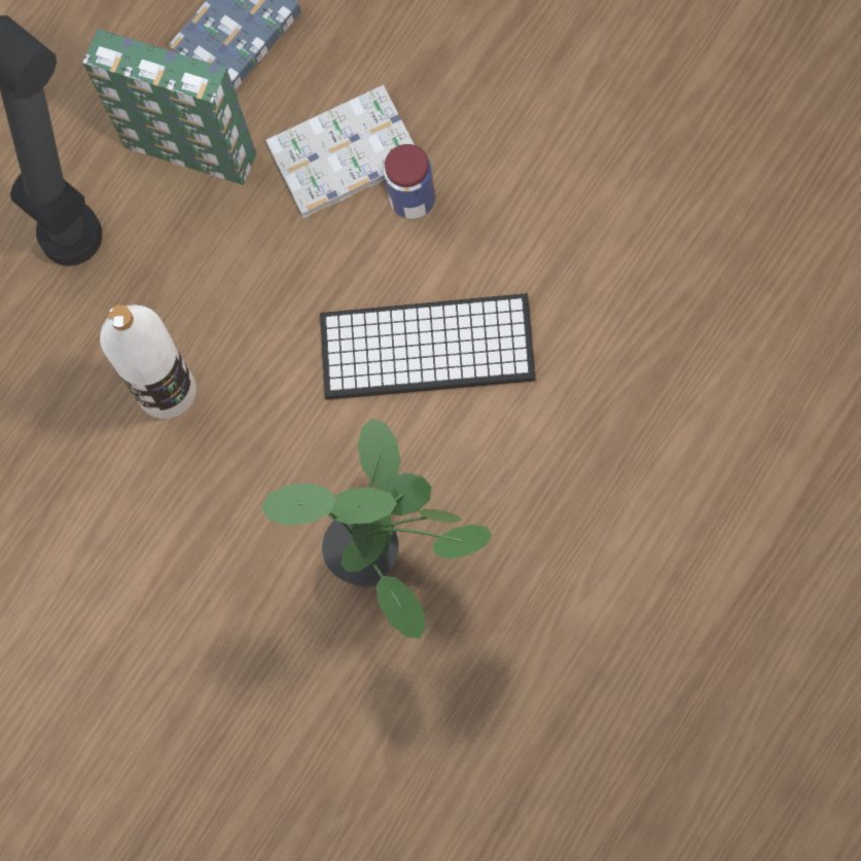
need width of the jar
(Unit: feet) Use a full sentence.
Measured across, the jar comes to 0.2 feet.
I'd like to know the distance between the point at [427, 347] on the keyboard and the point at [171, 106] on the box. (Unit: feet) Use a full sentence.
From the point at [427, 347] on the keyboard to the point at [171, 106] on the box it is 1.6 feet.
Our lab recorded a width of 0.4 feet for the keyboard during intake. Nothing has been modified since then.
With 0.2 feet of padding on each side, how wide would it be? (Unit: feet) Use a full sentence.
That comes to 0.8 feet.
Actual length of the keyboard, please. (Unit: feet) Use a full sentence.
The true length of the keyboard, not its pixel size, is 0.9 feet.
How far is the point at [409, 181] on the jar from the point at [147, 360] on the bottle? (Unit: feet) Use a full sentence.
The point at [409, 181] on the jar and the point at [147, 360] on the bottle are 1.4 feet apart.
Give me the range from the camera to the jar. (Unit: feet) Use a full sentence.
In camera coordinates, the jar has a depth of 8.4 feet.
